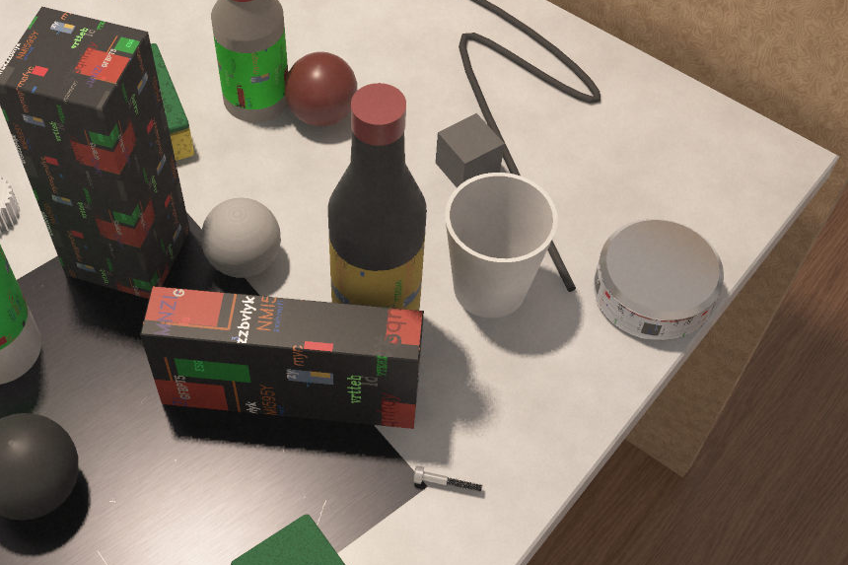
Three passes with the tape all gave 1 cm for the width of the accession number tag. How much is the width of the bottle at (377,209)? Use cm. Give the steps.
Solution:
Depth ≈ 69.5 cm
Opposite edges: (333, 192), (424, 198)
Apparent span = √((424 − 333)² + (198 − 192)²) = 91 px
Focal length ≈ 1180 px
True span = depth × apparent span ÷ focal length = 69.5 × 91 ÷ 1180 = 5.4 cm
